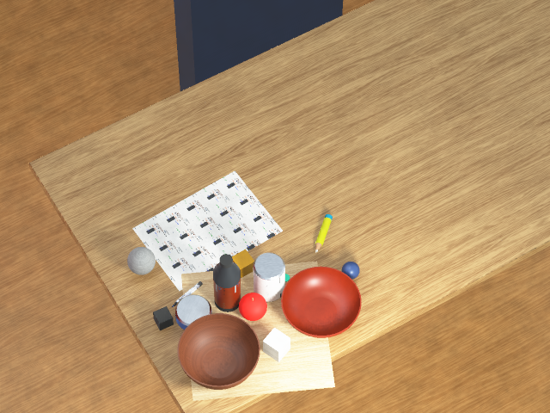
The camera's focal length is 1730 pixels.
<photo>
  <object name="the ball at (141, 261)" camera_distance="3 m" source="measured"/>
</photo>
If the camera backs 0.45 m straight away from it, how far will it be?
That comes to 3.45 m.

